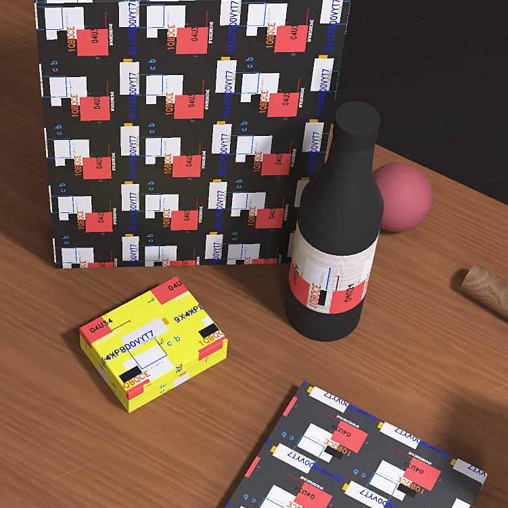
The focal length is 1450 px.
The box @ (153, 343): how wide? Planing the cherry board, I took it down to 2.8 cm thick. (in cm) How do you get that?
Depth: about 110.3 cm
Opposite edges: (99, 373), (206, 312)
Apparent span = sqrt((206 - 99)^2 + (373 - 312)^2) = 123 px
Real span = depth * apparent span / focal length = 110.3 * 123 / 1450 = 9.4 cm
